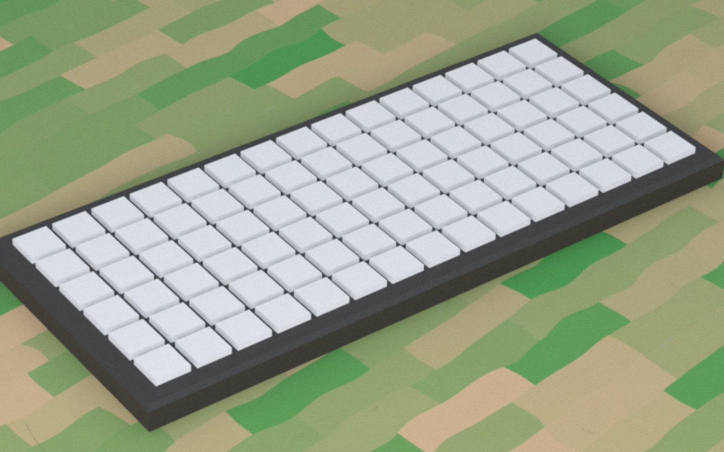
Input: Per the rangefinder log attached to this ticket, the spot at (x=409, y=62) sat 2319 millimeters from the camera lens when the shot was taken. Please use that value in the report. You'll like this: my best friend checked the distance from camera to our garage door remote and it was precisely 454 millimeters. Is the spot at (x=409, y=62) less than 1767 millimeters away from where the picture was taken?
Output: Nope.
